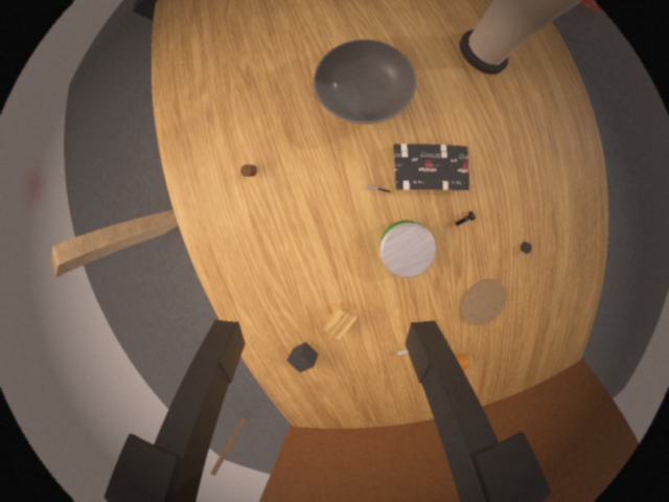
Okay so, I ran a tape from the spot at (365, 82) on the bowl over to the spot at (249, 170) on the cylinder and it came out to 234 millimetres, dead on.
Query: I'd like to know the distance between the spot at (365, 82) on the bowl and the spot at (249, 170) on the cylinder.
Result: 234 millimetres
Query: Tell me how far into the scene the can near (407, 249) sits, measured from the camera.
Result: 311 millimetres
